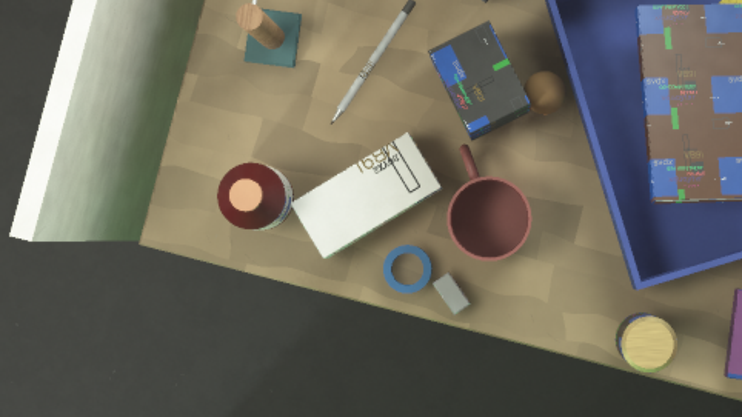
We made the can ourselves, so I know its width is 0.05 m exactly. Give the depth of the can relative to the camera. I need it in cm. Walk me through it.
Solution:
True size ≈ 5.0 cm (from the question)
Endpoints: (617, 328), (672, 356)
Apparent size = √((672 - 617)² + (356 - 328)²) = 62 px
Focal length ≈ 2620 px
Distance from the camera = focal length × true size / apparent size = 2620 × 5.0 / 62 = 211.3 cm
